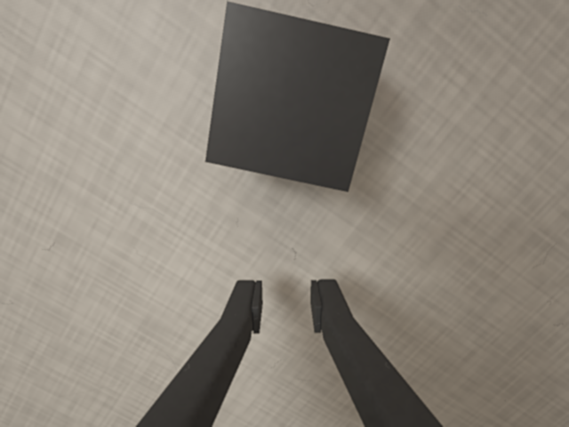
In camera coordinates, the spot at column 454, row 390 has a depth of 17.9 cm.
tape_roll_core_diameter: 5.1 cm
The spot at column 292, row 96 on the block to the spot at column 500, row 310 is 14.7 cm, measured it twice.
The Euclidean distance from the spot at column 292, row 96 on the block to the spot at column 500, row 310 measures 14.7 cm.
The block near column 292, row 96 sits 9.5 cm from the camera.
